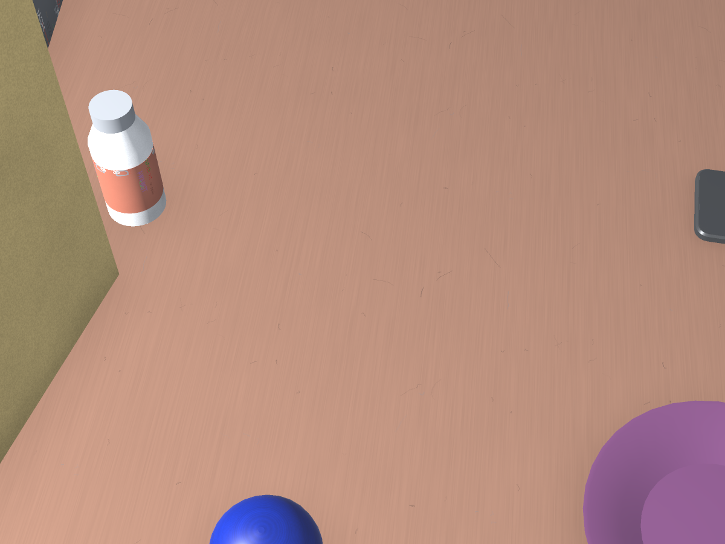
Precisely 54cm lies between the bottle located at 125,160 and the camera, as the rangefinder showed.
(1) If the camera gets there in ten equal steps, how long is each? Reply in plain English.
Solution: It works out to 5.4cm.
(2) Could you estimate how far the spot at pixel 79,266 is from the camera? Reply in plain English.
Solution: The z-distance from the camera to the spot at pixel 79,266 is 51.6cm.
